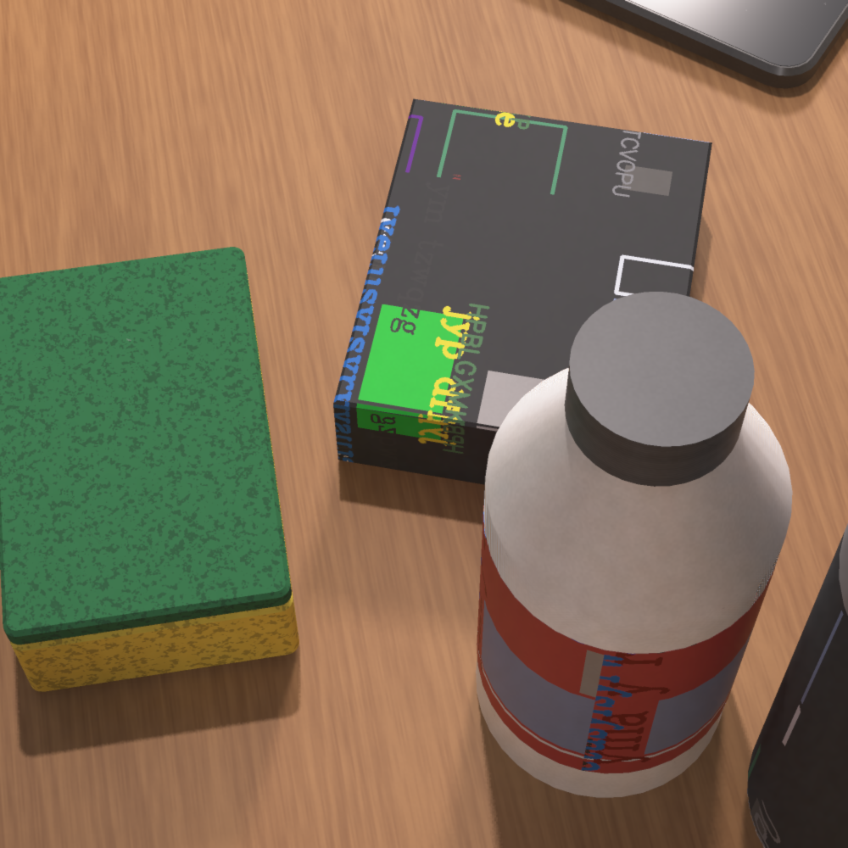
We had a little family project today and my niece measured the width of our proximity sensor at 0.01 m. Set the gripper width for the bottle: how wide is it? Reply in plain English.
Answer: Around 0.054 m, I'd say.
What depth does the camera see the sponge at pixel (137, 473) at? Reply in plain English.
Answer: Estimated at 0.393 m.
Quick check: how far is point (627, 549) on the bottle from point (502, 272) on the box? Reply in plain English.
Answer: Just about 0.135 m.
